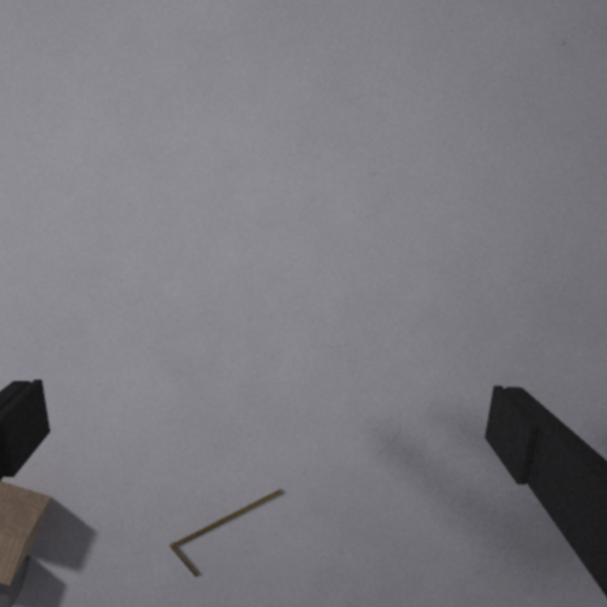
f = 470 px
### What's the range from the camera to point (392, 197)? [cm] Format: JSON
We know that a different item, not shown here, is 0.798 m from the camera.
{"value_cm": 25.1}

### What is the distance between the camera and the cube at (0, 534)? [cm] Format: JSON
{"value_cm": 25.6}

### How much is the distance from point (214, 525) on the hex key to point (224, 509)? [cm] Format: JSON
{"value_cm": 1.2}

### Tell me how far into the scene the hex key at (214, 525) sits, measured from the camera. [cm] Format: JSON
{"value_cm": 30.6}

